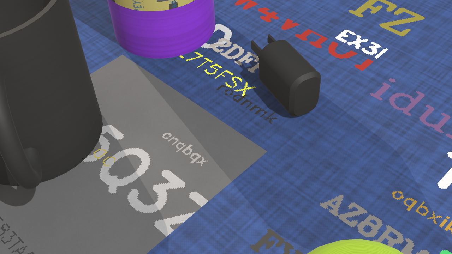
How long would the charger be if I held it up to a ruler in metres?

0.049 m

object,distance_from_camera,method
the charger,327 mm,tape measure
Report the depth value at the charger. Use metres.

0.327 m

